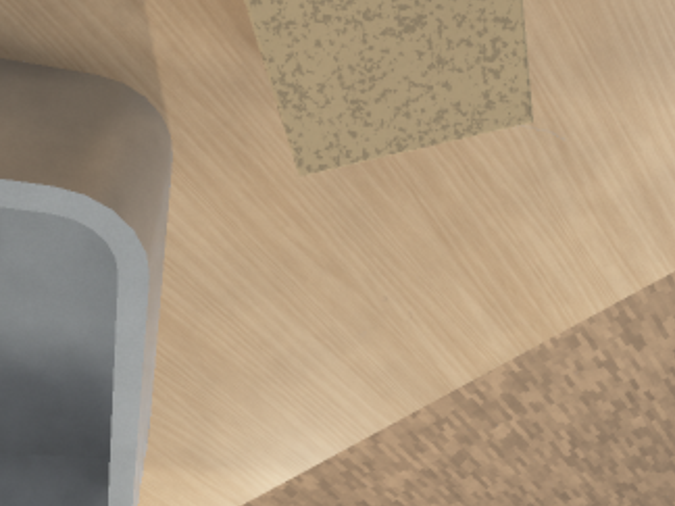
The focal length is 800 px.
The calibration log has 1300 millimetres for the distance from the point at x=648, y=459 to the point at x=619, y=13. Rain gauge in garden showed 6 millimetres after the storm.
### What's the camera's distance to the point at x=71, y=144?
Around 155 millimetres

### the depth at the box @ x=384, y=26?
Around 130 millimetres

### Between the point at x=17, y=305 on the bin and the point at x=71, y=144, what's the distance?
Around 75 millimetres

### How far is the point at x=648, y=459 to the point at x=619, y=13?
1300 millimetres

